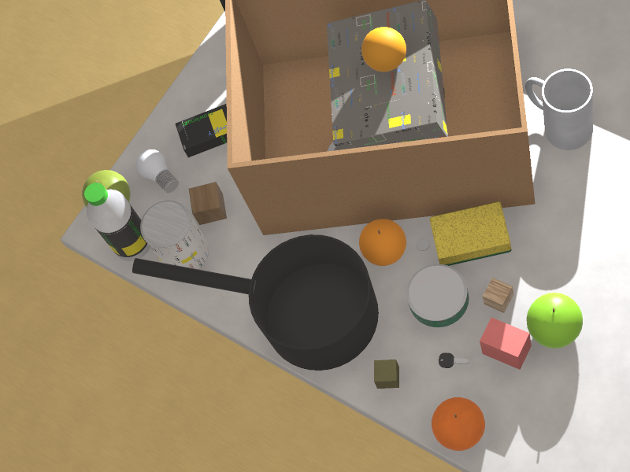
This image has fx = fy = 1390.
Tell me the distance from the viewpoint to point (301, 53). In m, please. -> 2.15
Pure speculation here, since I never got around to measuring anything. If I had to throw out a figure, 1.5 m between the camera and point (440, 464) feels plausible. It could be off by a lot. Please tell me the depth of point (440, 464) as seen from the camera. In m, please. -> 2.51
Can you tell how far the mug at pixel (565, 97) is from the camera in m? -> 2.01
